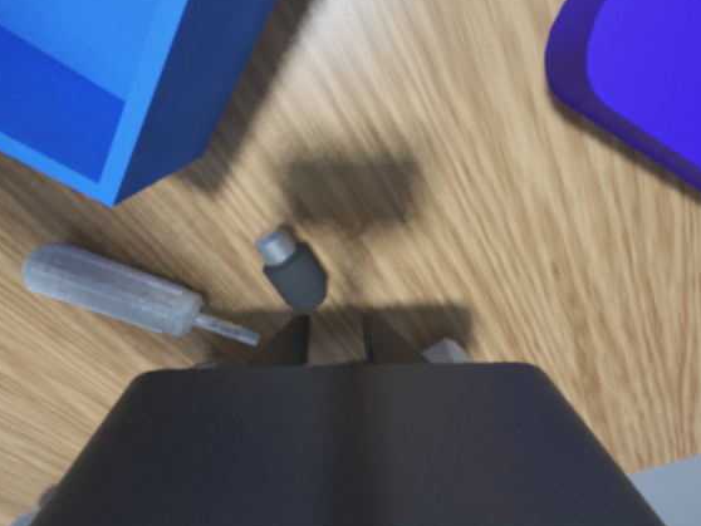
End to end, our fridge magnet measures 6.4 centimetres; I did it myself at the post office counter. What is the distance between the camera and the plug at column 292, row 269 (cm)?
12.5

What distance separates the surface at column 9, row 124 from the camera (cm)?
6.1

